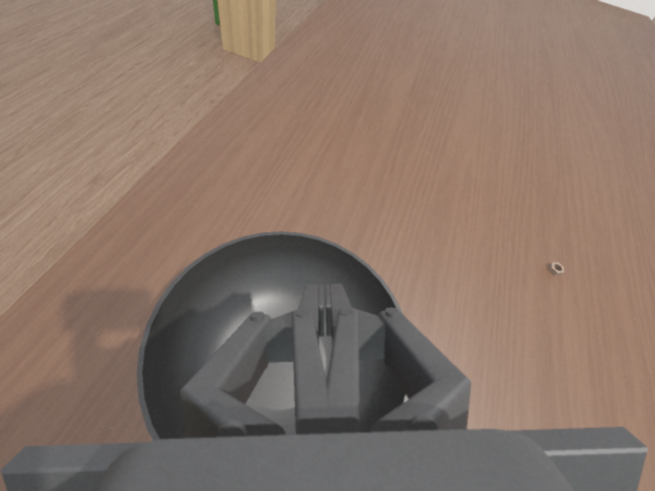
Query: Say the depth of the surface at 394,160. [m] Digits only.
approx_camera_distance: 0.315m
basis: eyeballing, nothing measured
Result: 0.416
